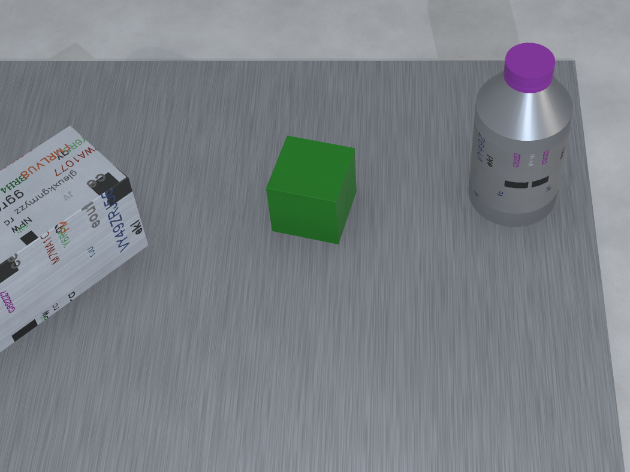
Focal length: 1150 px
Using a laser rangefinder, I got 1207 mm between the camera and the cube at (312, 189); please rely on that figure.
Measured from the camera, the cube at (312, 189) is 1207 mm away.
